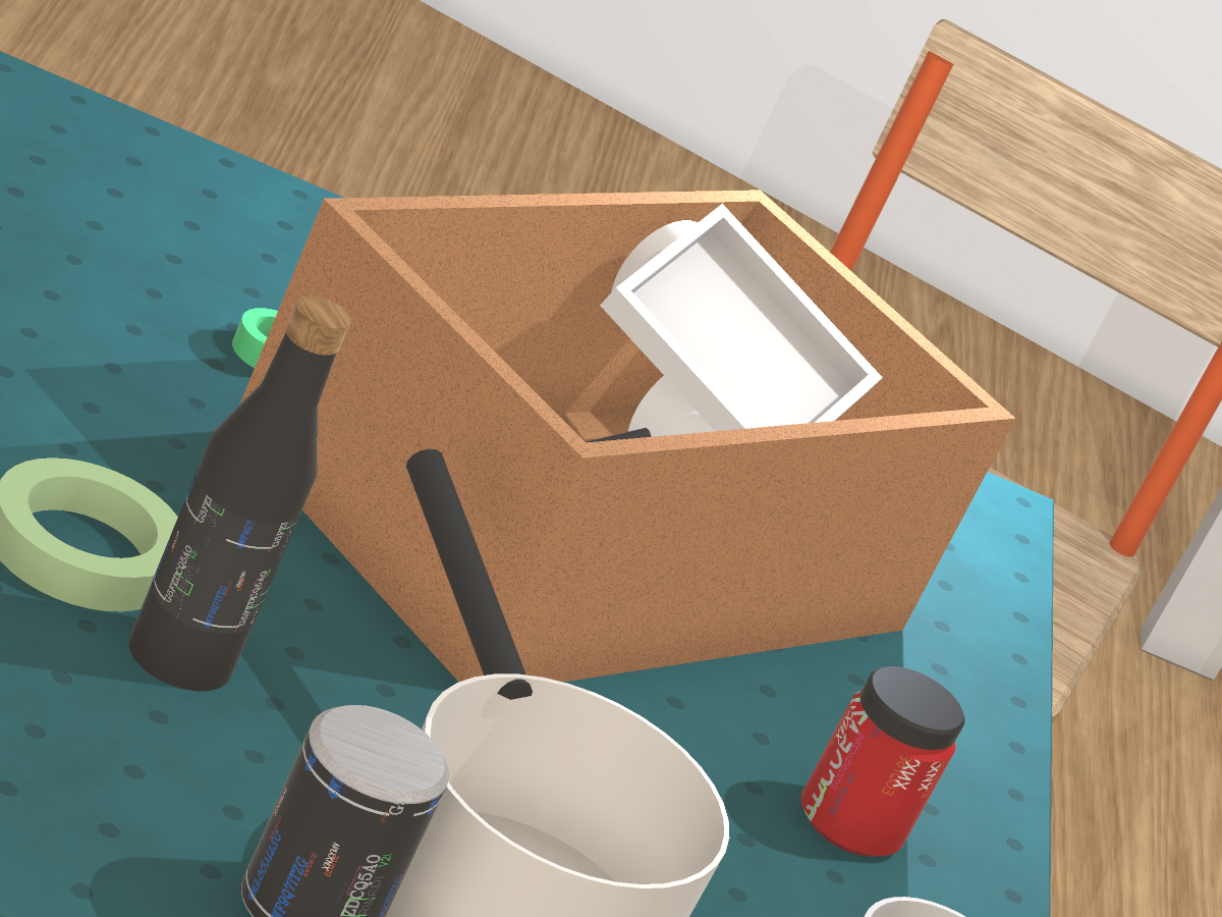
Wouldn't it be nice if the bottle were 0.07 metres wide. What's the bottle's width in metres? 0.06
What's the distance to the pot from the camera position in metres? 1.95
